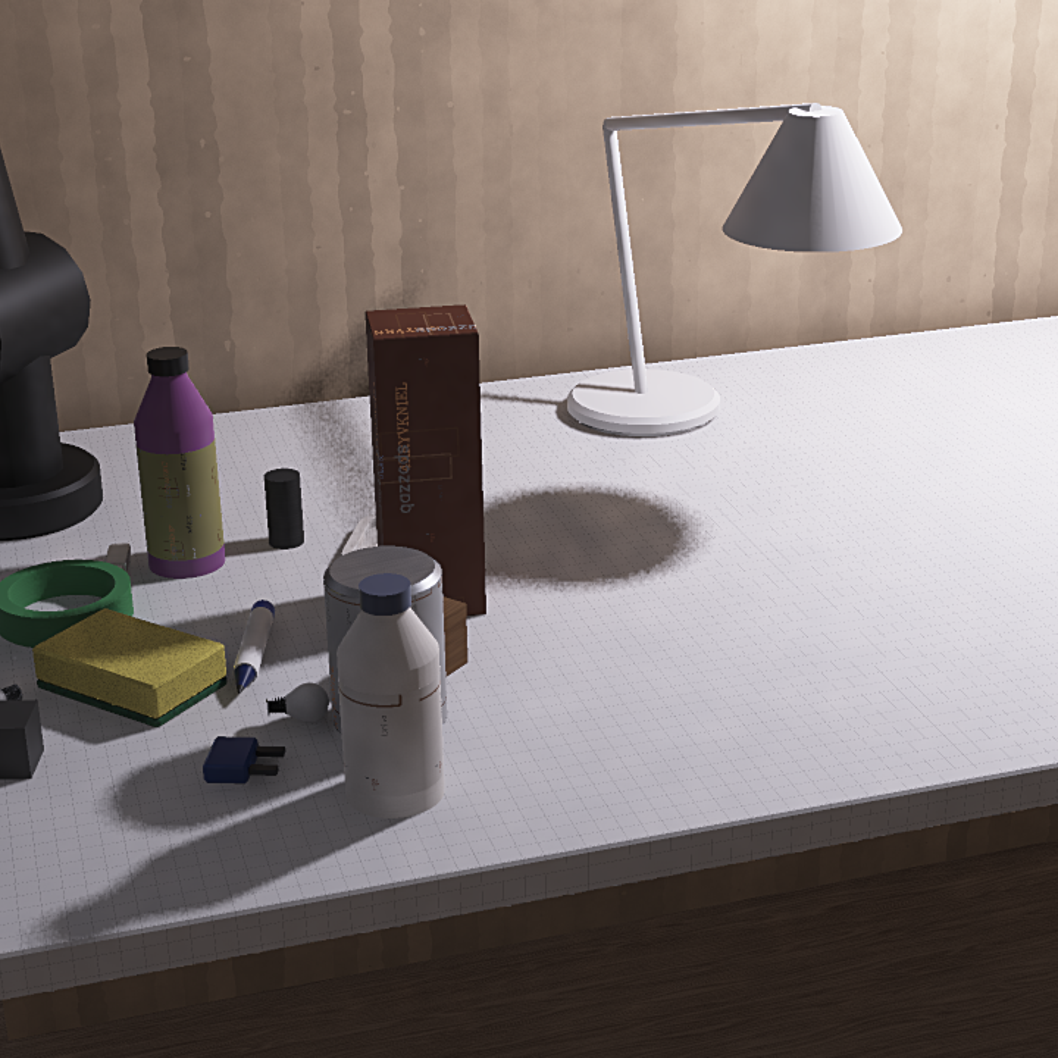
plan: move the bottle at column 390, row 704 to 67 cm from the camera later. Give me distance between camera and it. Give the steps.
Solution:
True size ≈ 14.7 cm
Endpoints: (383, 573), (397, 817)
Apparent size = sqrt((397 - 383)^2 + (817 - 573)^2) = 244 px
Focal length ≈ 1950 px
Depth = focal length * true size / apparent size = 1950 * 14.7 / 244 = 117.5 cm
